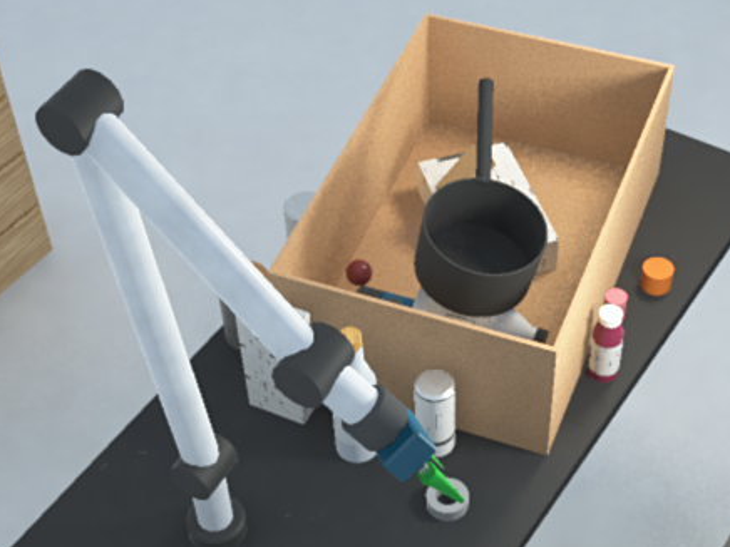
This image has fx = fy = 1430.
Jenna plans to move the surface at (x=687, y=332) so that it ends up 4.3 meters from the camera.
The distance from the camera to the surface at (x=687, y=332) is 3.3 meters.
